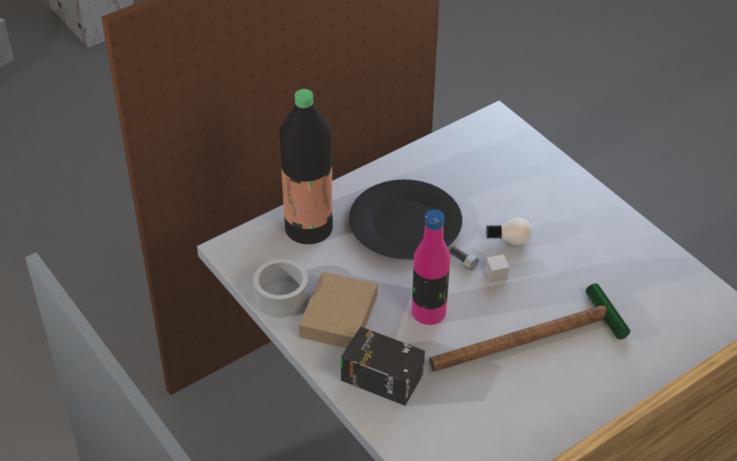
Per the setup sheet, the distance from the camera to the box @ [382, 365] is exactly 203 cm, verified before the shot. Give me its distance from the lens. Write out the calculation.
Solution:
Distance = 203.0 cm (as stated)
There's nothing to calculate: the depth is 203.0 cm.
